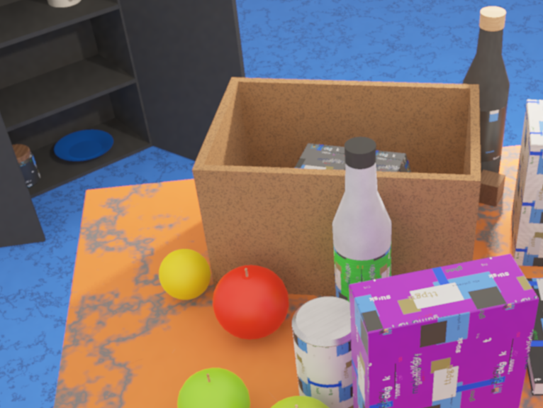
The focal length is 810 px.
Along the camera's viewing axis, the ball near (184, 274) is 919 mm out.
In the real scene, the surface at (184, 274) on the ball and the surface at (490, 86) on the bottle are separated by 442 mm, point to point.
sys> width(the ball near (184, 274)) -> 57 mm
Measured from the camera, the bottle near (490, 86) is 1021 mm away.
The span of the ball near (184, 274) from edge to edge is 57 mm.
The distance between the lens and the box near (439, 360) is 693 mm.
